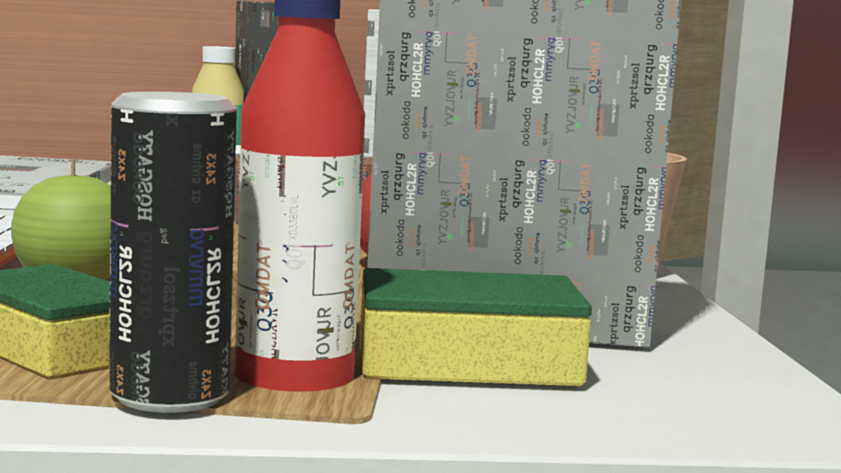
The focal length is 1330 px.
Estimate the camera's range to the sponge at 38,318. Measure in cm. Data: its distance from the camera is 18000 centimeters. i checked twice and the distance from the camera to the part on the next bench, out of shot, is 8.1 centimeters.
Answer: Roughly 61 centimeters. The 18000 centimeters figure must have the wrong number or unit.
